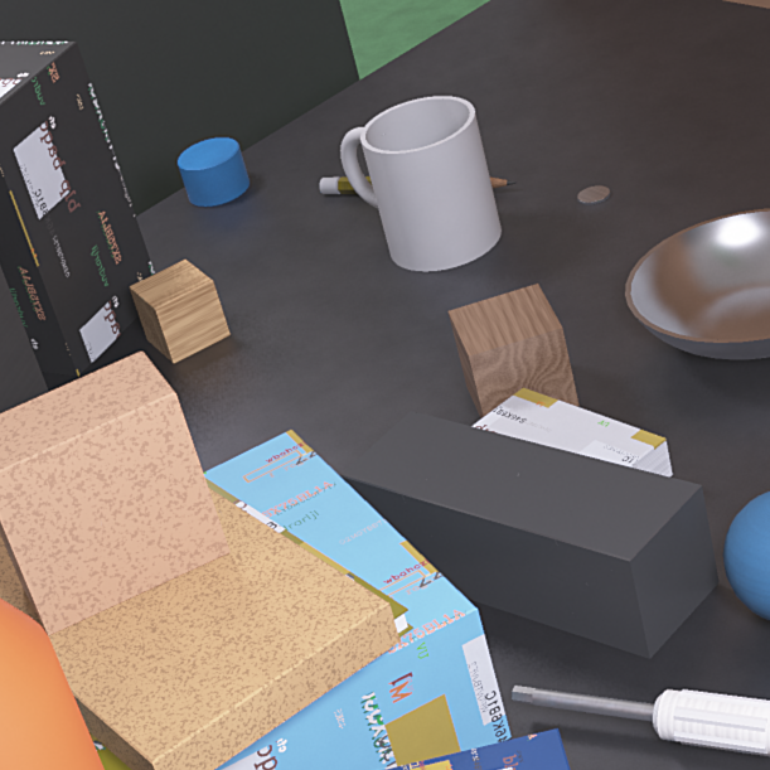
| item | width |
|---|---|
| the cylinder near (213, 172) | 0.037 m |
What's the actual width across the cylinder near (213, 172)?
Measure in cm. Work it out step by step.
Actual size ≈ 3.7 cm (given)
Answer: 3.7 cm
